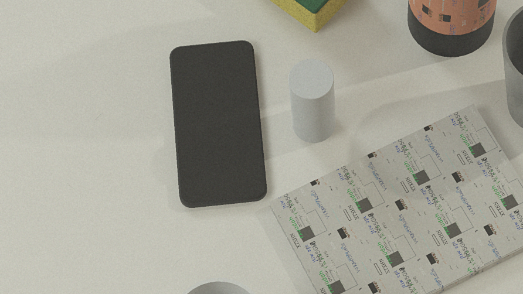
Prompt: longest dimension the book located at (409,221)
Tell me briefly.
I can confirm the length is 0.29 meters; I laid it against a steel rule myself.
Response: 0.29 meters, as you mentioned.

